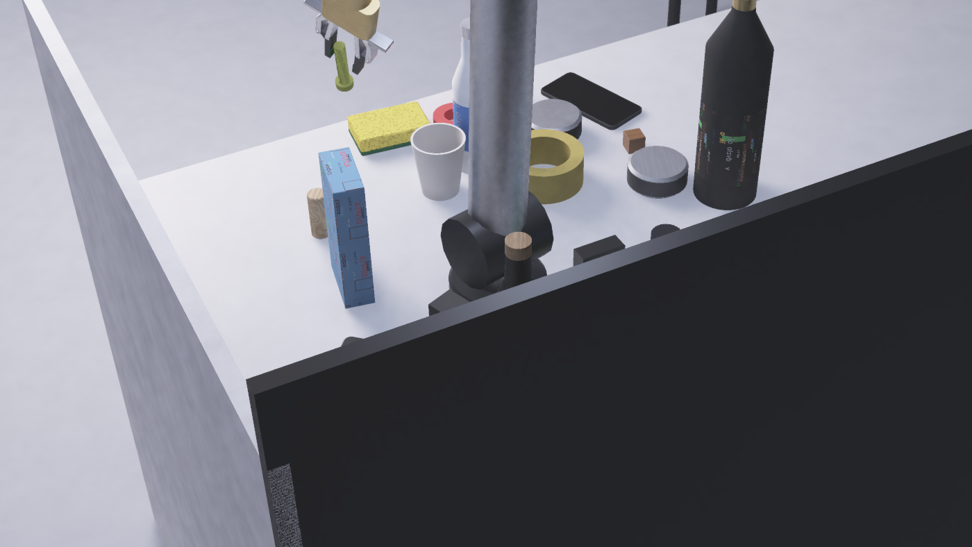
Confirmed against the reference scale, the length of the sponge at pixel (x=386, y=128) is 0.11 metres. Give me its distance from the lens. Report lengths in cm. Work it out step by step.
Physical size ~ 11.0 cm, as given
Endpoints: (352, 136), (428, 119)
Apparent size = sqrt((428 - 352)**2 + (136 - 119)**2) = 78 px
Focal length ~ 1470 px
Distance from the camera = focal length * physical size / apparent size = 1470 * 11.0 / 78 = 207.3 cm
